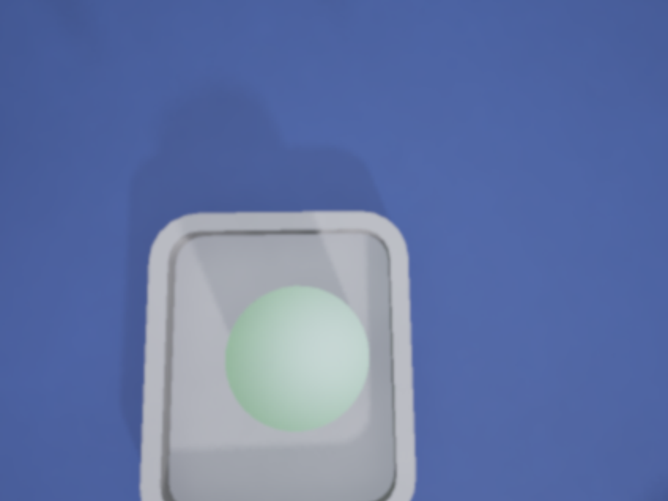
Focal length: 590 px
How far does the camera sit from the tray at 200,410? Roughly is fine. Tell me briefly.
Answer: Close to 20 centimetres.
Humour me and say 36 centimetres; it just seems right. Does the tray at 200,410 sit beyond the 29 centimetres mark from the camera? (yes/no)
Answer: no
